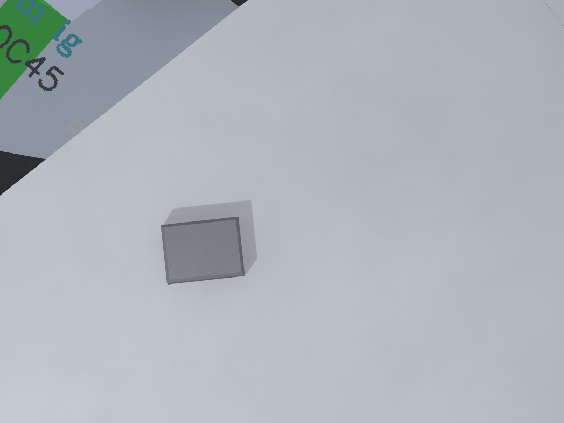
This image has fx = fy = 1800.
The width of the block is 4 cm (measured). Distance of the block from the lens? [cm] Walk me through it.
Real size ≈ 4.0 cm (from the question)
Edge pixels: (163, 254), (241, 246)
Size in pixels = √((241 - 163)² + (254 - 246)²) = 78 px
Depth = focal length · real size / size in pixels = 1800 · 4.0 / 78 = 92.3 cm
